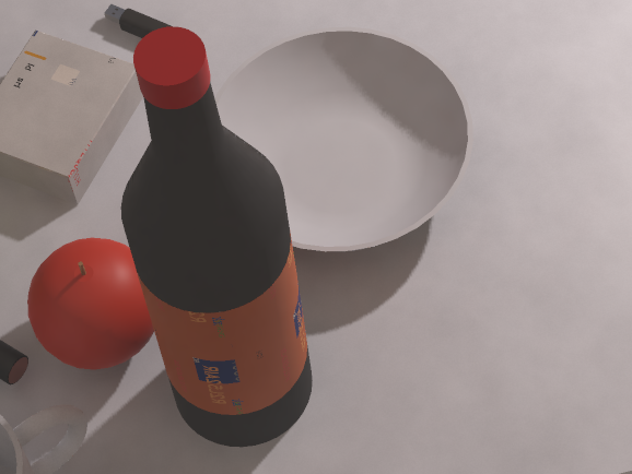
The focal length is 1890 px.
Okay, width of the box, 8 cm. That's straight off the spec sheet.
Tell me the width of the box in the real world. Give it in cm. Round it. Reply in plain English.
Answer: Width-wise, the box comes in at 8 cm.
